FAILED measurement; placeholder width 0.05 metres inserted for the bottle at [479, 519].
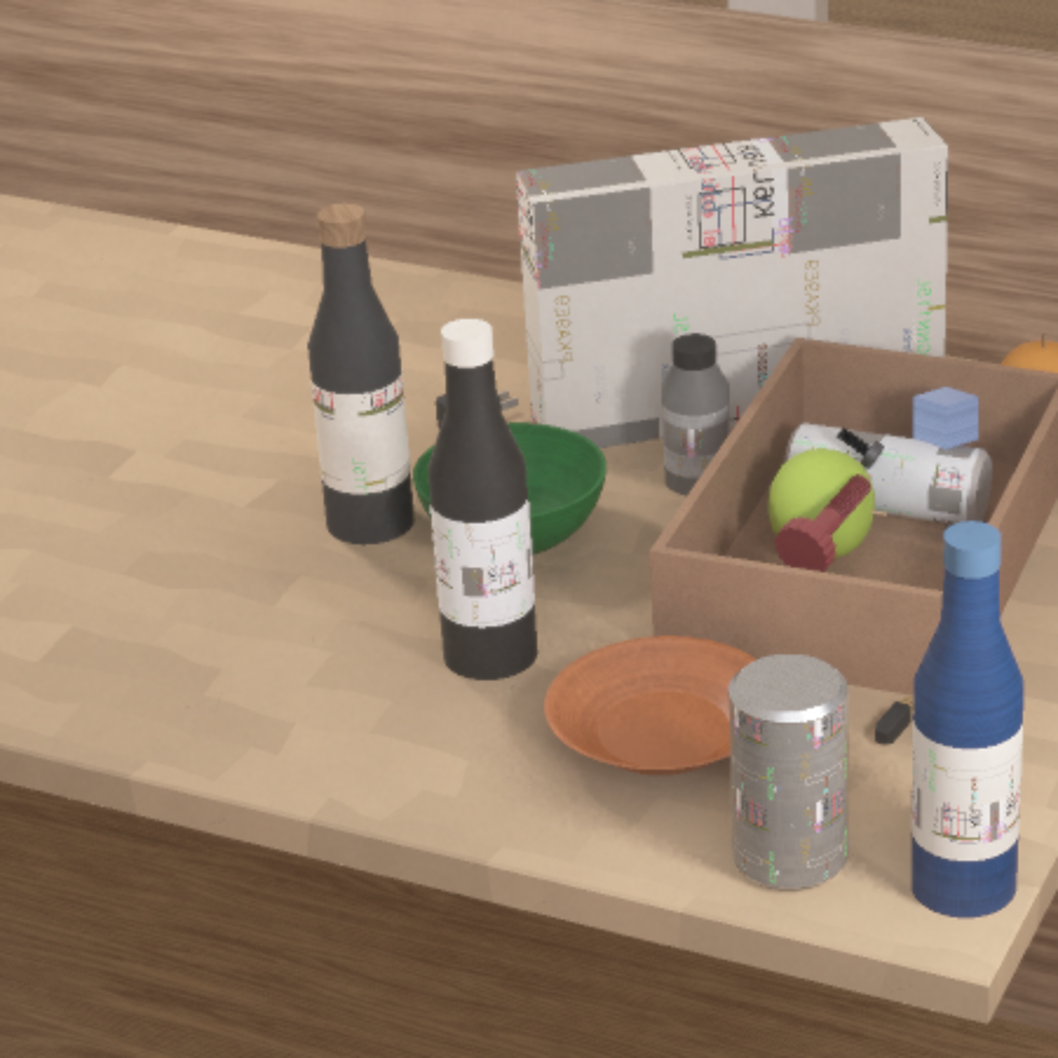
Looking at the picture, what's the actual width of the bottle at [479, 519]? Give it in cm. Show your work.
Distance from the camera ≈ 185.1 cm
Edge pixels: (430, 503), (526, 496)
Span in pixels = √((526 - 430)² + (503 - 496)²) = 96 px
Focal length ≈ 3040 px
Actual span = distance from the camera · span in pixels / focal length = 185.1 · 96 / 3040 = 5.8 cm
